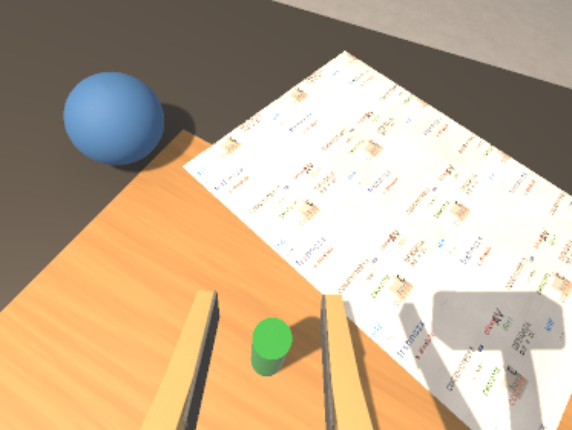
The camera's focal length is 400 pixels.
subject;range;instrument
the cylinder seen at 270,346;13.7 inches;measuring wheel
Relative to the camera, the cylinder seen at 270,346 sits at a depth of 13.7 inches.
